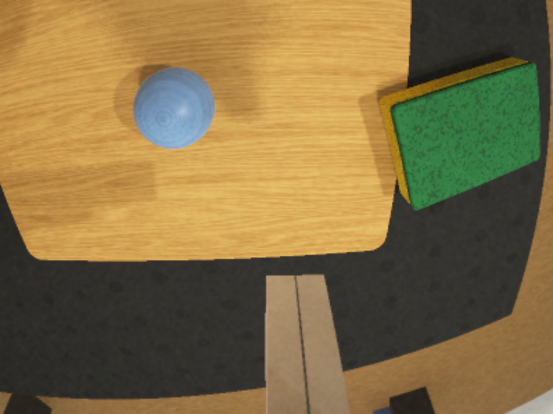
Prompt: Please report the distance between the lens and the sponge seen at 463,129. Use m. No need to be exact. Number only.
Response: 0.18

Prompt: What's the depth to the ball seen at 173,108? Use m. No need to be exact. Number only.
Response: 0.15

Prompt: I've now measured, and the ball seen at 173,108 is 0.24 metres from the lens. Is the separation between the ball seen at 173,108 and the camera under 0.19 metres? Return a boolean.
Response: false

